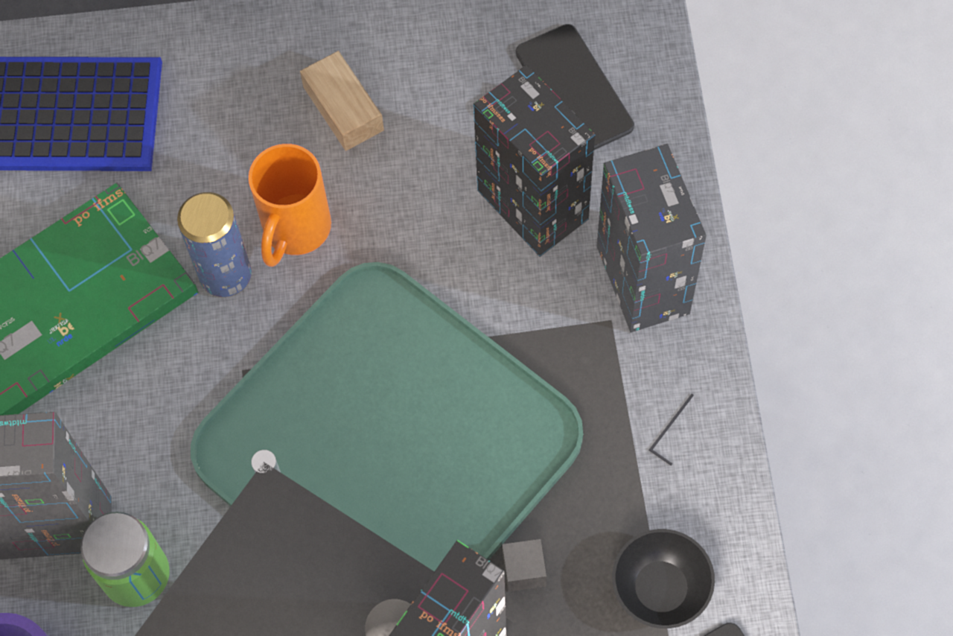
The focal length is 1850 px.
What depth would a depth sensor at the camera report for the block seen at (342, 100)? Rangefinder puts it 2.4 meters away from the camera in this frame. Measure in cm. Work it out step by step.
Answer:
Depth = 240.0 cm (as stated)
No estimate is needed, so the answer is 240.0 cm.
